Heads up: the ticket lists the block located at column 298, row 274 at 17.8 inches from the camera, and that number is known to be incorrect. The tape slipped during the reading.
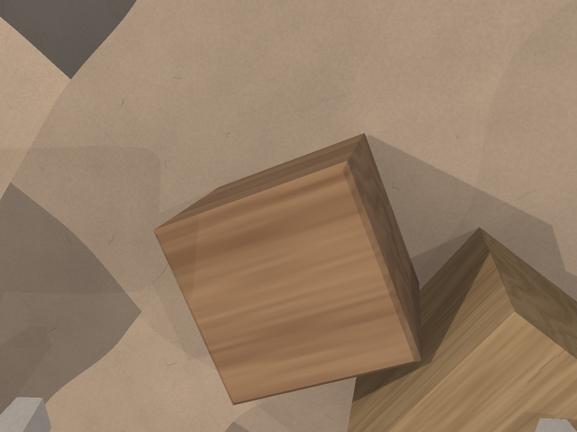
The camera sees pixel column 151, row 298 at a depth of 6.5 inches.
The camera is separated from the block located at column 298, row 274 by 4.2 inches.
